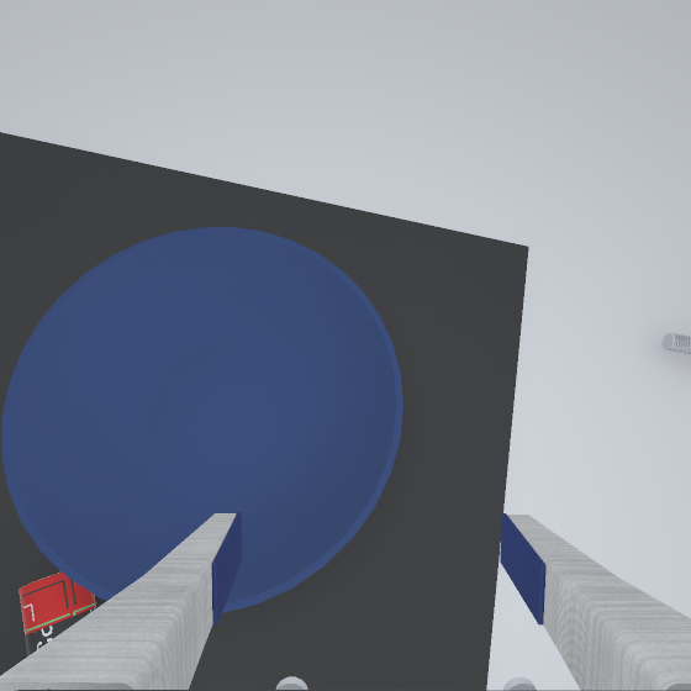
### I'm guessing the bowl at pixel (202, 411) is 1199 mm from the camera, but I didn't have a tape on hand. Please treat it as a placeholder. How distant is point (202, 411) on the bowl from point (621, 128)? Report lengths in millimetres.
roughly 332 mm

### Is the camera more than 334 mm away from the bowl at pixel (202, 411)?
No

